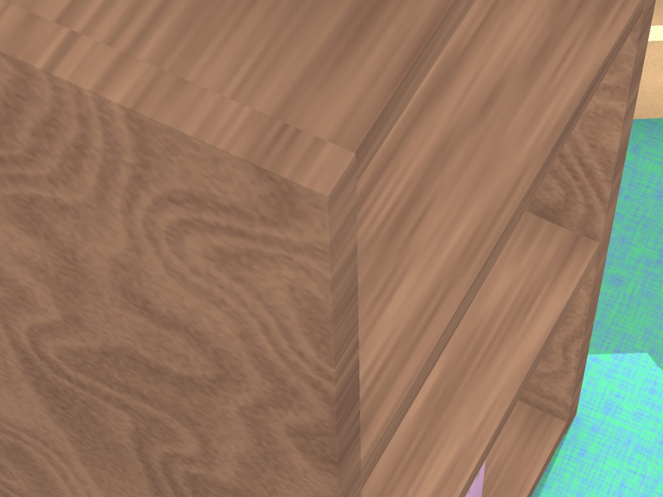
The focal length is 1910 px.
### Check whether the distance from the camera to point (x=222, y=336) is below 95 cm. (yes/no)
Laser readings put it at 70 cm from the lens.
Yes

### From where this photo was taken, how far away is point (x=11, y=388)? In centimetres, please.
85.8 cm

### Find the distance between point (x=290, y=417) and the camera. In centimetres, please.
72.7 cm

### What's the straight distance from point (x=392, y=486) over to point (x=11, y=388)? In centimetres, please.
25.5 cm

